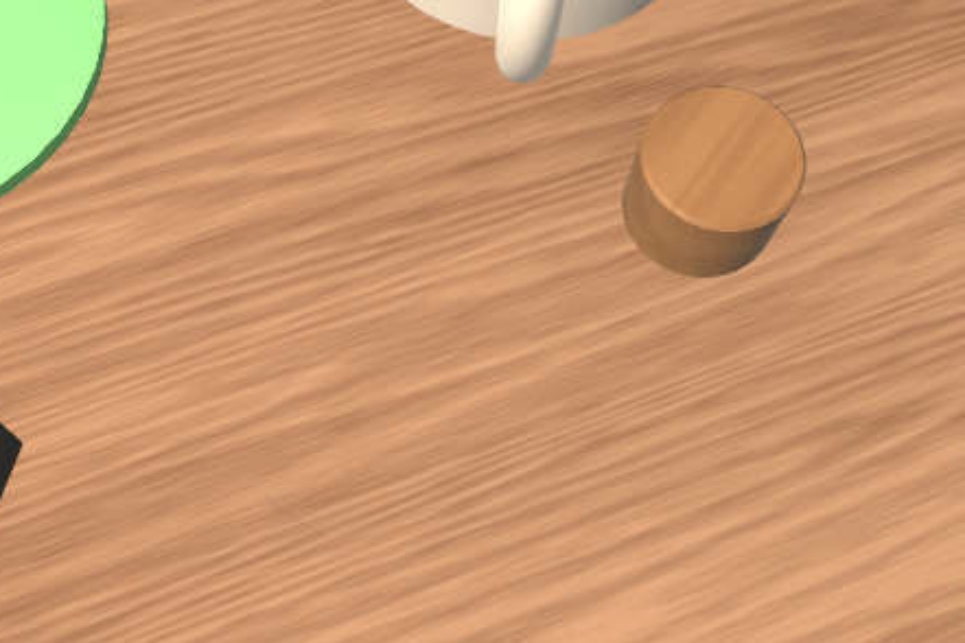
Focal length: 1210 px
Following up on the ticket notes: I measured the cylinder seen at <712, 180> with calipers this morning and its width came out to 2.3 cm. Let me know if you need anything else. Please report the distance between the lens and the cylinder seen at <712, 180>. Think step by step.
Real size ≈ 2.3 cm (given)
Opposite edges: (639, 145), (782, 216)
Size in the image = √((782 - 639)² + (216 - 145)²) = 160 px
Distance = focal length × real size / size in the image = 1210 × 2.3 / 160 = 17.4 cm
